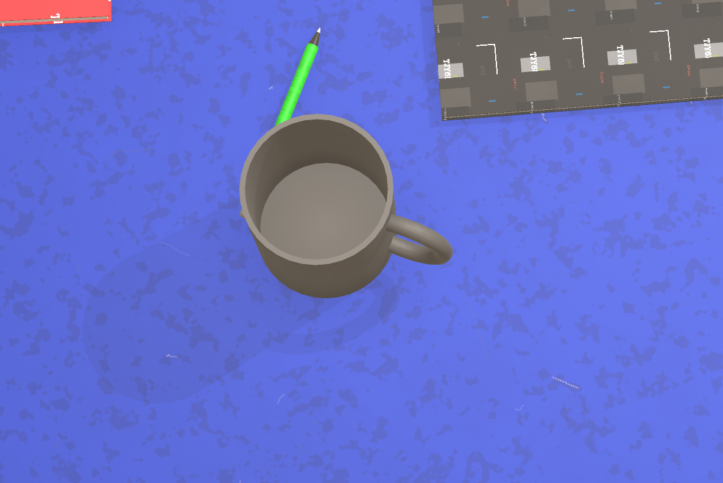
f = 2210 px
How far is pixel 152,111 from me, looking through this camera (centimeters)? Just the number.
132
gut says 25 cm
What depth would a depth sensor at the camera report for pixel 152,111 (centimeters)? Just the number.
132
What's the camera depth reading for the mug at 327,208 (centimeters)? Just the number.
130
